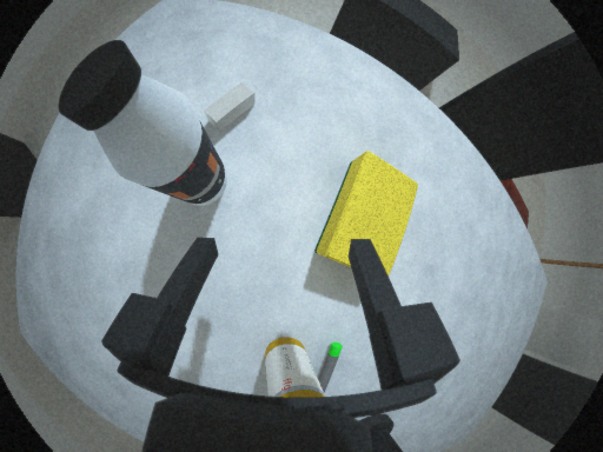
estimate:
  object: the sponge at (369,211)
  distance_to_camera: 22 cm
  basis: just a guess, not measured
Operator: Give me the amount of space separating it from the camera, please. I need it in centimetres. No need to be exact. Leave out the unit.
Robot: 17
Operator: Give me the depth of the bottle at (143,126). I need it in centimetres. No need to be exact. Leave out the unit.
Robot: 5
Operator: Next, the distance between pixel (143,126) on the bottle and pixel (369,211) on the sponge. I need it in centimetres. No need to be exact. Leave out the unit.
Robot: 17
